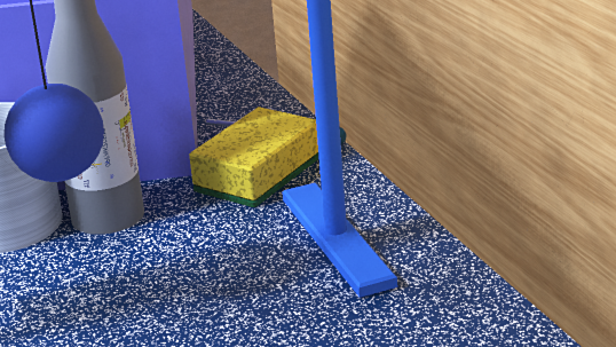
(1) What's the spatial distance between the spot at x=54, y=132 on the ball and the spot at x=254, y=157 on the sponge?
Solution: 0.245m
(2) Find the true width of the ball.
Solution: 0.065m
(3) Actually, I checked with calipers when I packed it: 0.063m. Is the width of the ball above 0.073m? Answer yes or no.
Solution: no
